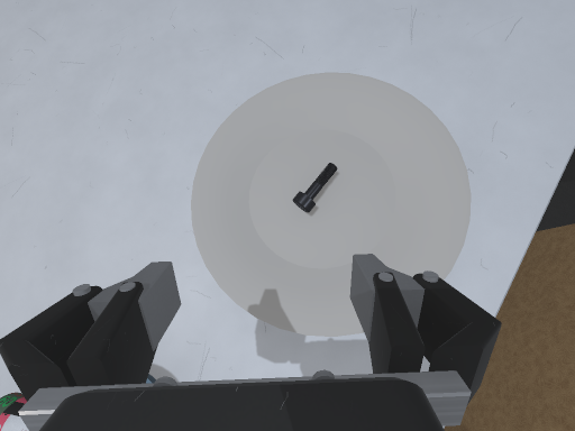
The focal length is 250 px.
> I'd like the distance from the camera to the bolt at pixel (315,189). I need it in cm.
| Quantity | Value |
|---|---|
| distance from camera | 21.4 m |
About 21.4 cm, going by the photo. Is 21.4 m a typo?
